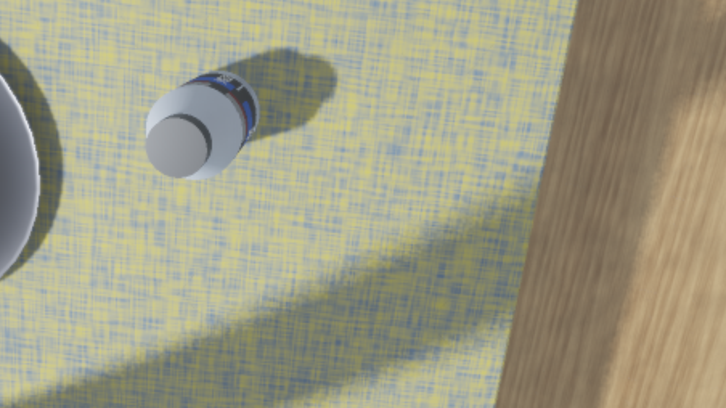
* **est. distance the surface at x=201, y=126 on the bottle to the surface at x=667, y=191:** 954 mm
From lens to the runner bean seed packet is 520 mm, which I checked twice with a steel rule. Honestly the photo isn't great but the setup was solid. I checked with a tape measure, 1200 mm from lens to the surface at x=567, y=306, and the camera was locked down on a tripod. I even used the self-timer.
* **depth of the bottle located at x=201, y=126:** 361 mm
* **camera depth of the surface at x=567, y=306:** 1200 mm
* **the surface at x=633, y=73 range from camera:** 1092 mm
